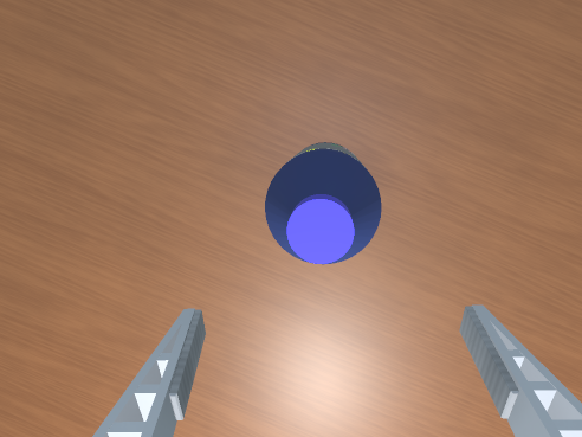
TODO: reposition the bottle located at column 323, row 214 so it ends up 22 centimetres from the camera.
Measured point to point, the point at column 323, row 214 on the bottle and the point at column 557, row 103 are 25.1 centimetres apart.
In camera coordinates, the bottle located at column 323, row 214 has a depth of 17.7 centimetres.
